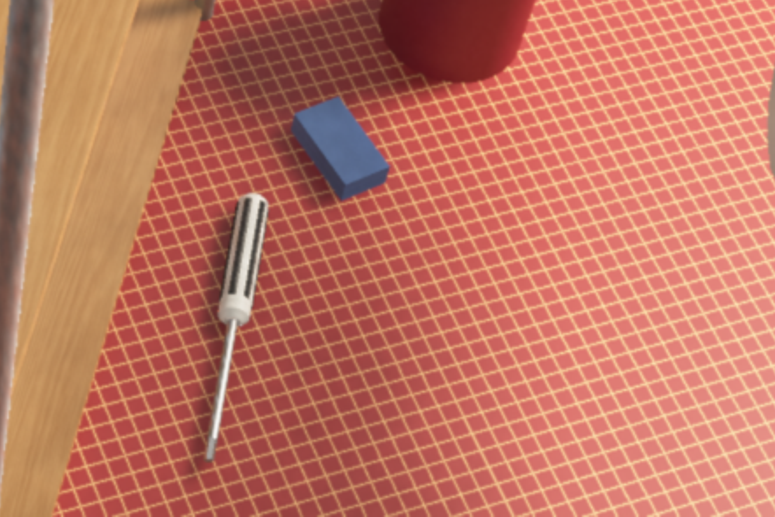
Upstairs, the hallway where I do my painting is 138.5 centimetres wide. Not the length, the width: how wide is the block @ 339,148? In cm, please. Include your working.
Depth ≈ 118.4 cm
Edge pixels: (315, 165), (363, 132)
Size in the image = √((363 - 315)² + (165 - 132)²) = 58 px
Focal length ≈ 2600 px
True size = depth × size in the image / focal length = 118.4 × 58 / 2600 = 2.6 cm
